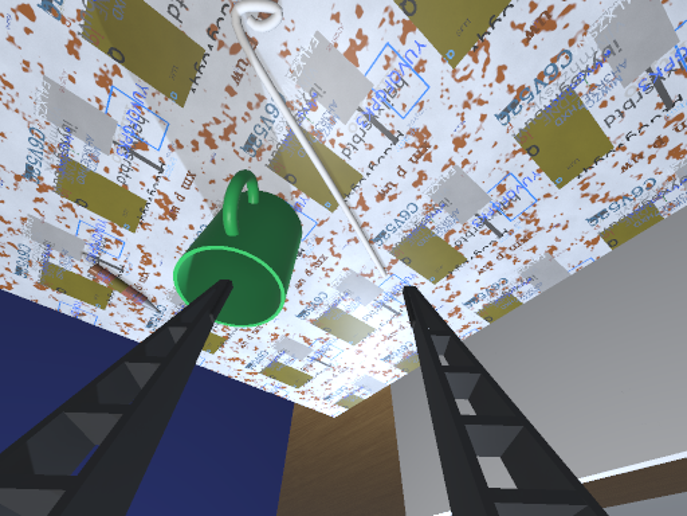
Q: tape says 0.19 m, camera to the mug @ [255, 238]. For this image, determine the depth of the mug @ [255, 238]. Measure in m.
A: 0.19 m
